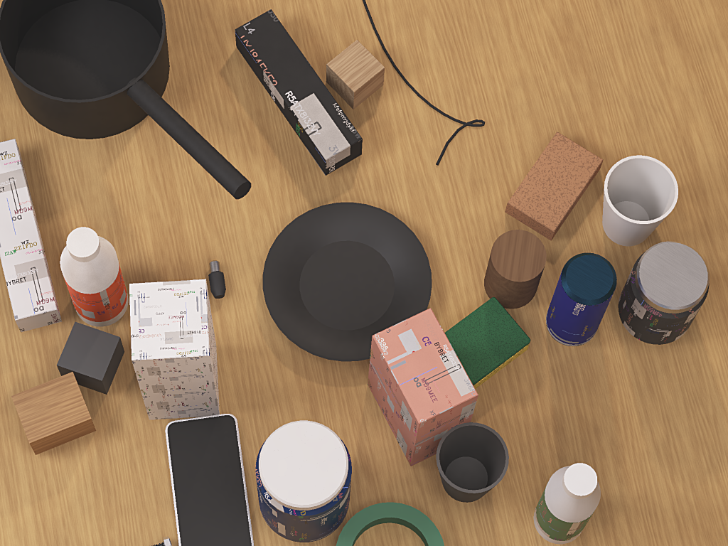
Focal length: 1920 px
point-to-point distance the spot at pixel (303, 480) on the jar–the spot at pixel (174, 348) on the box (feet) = 0.5
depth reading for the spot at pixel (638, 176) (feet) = 6.3
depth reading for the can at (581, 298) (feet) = 5.9
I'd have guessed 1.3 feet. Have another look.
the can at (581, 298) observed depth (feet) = 5.9
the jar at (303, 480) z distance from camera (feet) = 5.7
